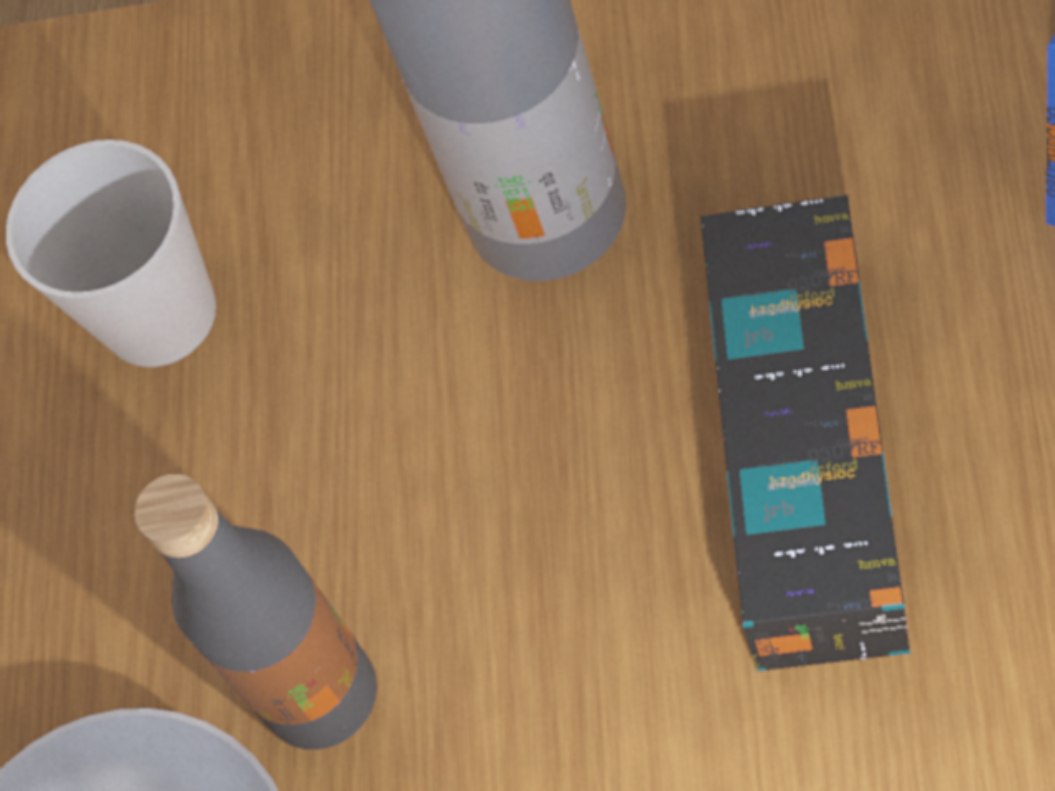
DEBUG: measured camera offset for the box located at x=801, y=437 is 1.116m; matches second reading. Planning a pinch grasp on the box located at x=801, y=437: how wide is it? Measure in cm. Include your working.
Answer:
Distance from the camera = 111.6 cm (your figure)
Edges: (724, 445), (880, 423)
Apparent span = √((880 − 724)² + (445 − 423)²) = 158 px
Focal length ≈ 2380 px
Real span = distance from the camera × apparent span / focal length = 111.6 × 158 / 2380 = 7.4 cm
